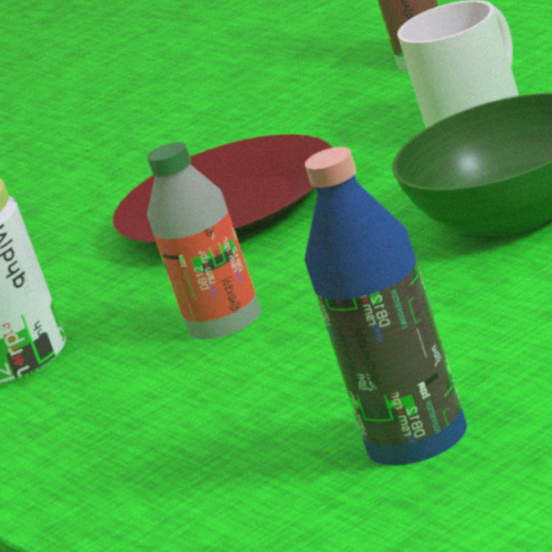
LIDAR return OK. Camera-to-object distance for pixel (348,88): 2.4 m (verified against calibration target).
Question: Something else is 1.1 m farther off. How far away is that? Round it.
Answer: Going by the figure you gave, it's 3.5 m.

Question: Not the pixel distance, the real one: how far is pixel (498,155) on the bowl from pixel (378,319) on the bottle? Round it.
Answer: It comes to 0.4 m.

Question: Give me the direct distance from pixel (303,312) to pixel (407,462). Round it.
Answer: It comes to 0.3 m.

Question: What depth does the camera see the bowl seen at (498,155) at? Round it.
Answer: 2.1 m.

